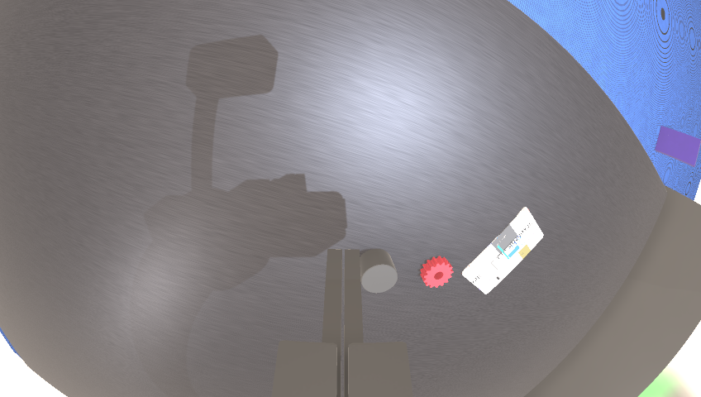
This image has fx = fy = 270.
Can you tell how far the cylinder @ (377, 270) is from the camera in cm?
18.7 centimetres
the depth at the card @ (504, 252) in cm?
22.4 centimetres
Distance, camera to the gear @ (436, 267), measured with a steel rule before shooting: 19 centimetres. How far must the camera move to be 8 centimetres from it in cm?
11 centimetres
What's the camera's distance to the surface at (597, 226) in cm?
21.7 centimetres
